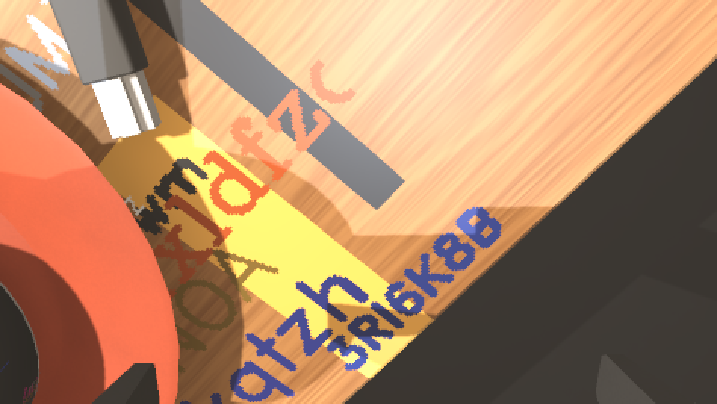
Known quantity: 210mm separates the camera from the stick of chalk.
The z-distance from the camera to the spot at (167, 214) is 172mm.
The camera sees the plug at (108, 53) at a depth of 143mm.
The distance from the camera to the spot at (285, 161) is 168mm.
